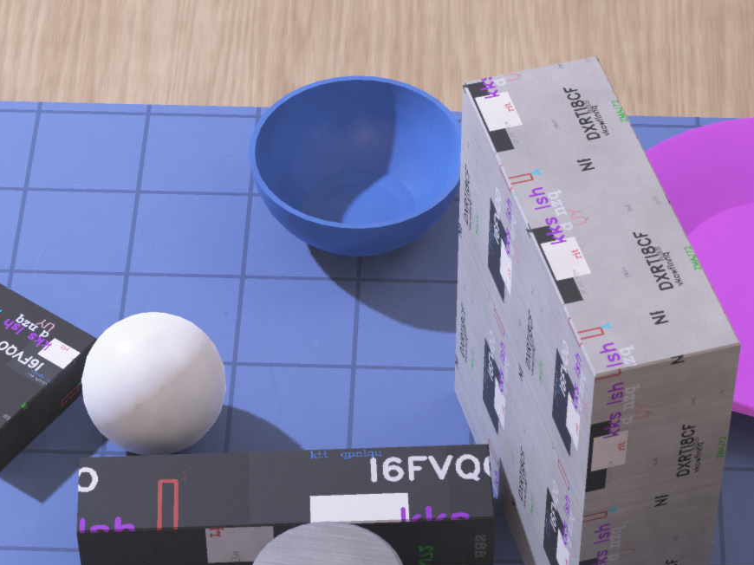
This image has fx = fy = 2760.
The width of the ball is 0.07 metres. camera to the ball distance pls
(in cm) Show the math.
Actual span = 7.0 cm (from the question)
Endpoints: (82, 383), (225, 383)
Span in the image = 225 − 82 = 143 px
Depth = focal length × actual span / span in the image = 2760 × 7.0 / 143 = 135.1 cm
